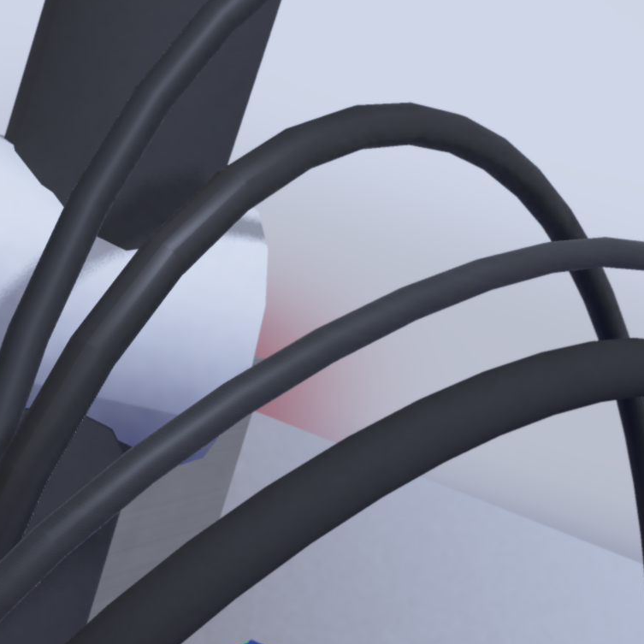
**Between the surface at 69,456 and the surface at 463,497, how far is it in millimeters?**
4376 millimetres

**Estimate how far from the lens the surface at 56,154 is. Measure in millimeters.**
433 millimetres

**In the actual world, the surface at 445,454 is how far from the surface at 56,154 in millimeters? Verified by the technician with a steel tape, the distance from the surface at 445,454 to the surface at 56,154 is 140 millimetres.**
140 millimetres

